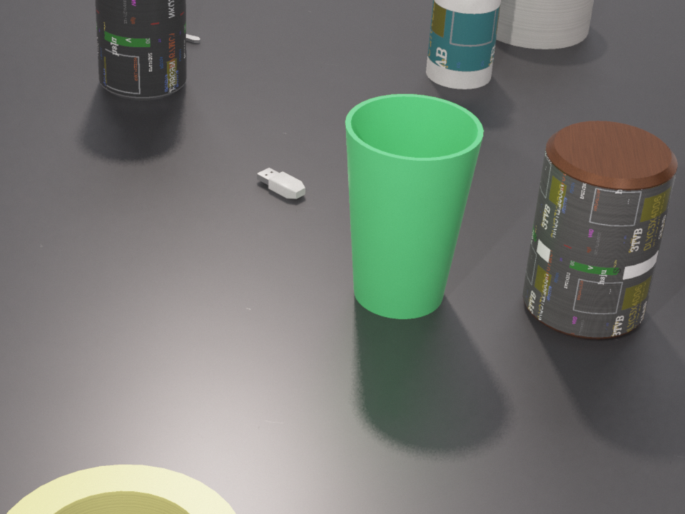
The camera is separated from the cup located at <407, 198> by 29.7 inches.
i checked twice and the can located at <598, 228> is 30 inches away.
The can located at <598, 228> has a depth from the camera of 30 inches.
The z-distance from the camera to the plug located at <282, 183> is 36.2 inches.
